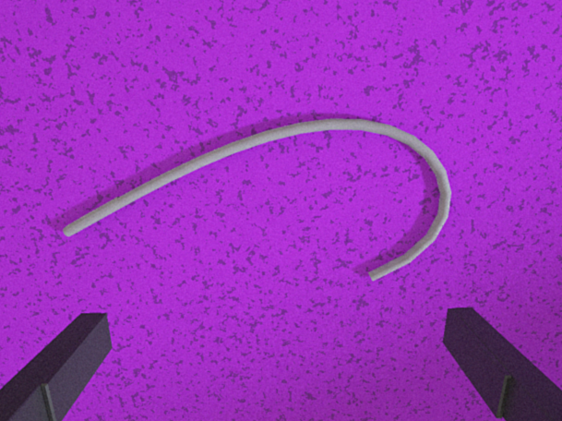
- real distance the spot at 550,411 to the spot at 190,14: 0.224 meters
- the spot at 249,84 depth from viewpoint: 0.206 meters
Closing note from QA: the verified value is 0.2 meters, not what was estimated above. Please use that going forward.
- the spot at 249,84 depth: 0.2 meters
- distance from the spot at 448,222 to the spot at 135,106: 0.204 meters
